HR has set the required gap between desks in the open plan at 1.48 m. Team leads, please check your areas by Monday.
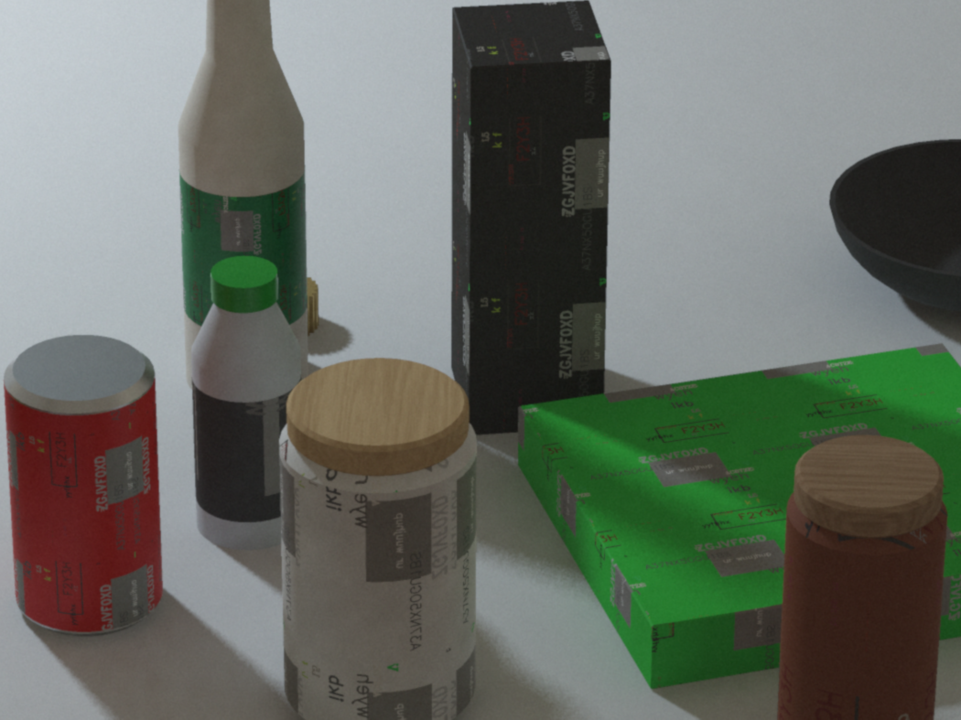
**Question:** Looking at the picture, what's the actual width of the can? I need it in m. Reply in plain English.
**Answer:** Close to 0.07 m.

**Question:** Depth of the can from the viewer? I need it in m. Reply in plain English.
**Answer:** Close to 1.95 m.

